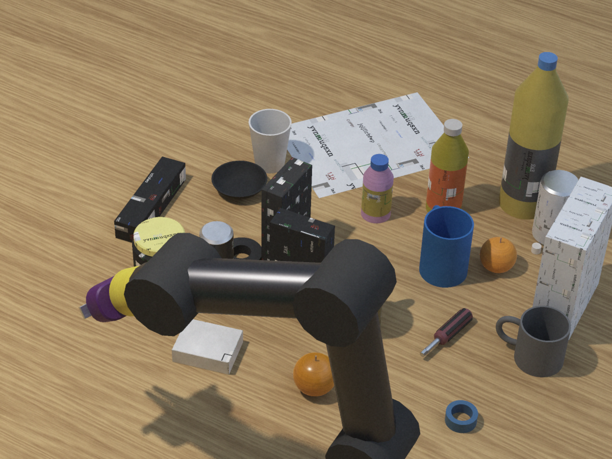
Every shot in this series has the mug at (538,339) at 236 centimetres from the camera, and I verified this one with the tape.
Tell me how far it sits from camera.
236 centimetres

